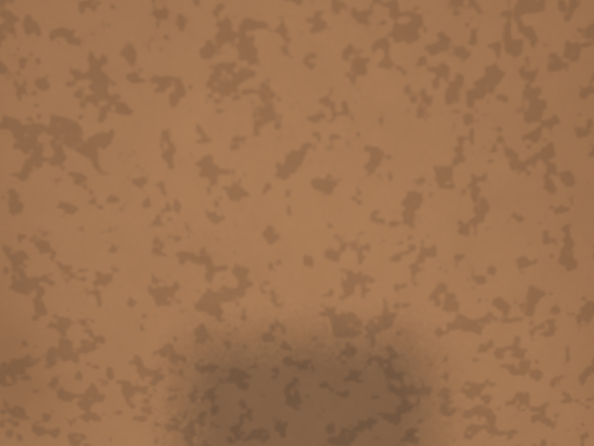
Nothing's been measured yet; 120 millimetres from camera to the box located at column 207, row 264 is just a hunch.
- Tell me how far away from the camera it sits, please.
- The depth is 110 millimetres.
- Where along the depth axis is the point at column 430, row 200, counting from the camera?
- The point at column 430, row 200 sits about 107 millimetres away.
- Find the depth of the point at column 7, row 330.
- About 113 millimetres from the camera.
